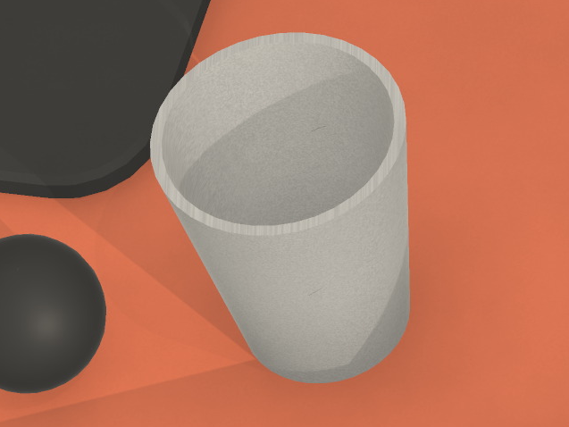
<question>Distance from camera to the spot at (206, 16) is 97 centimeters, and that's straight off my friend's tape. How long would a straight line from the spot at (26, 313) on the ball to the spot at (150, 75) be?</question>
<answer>10.8 centimeters.</answer>
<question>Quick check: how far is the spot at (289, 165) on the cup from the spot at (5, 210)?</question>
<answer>9.8 centimeters.</answer>
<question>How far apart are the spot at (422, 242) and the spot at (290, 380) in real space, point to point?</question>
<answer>5.6 centimeters.</answer>
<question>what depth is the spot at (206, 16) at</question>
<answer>97 centimeters.</answer>
